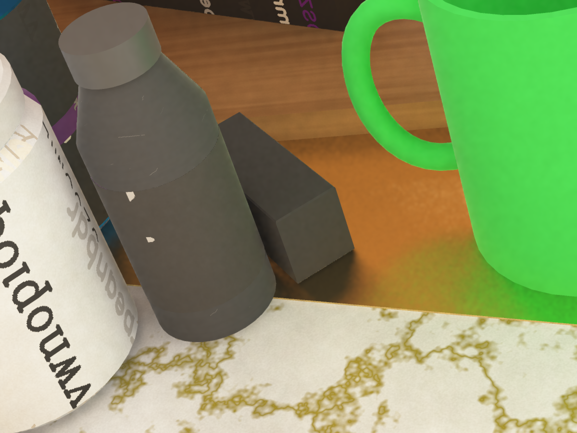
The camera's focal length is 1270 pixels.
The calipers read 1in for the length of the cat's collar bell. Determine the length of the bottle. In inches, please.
Around 4.9in.
